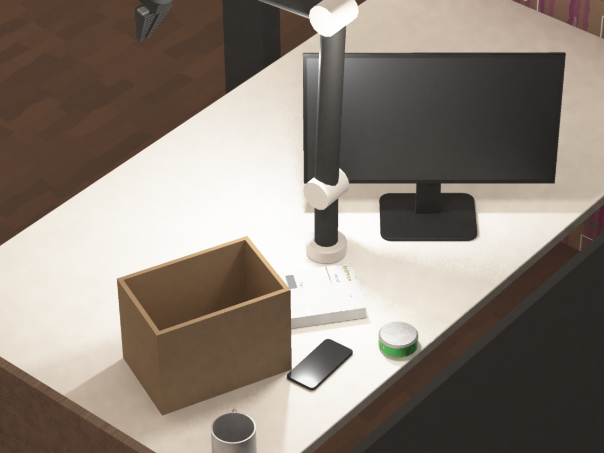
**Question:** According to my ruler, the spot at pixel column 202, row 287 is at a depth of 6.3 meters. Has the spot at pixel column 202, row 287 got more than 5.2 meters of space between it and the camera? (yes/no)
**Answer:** yes

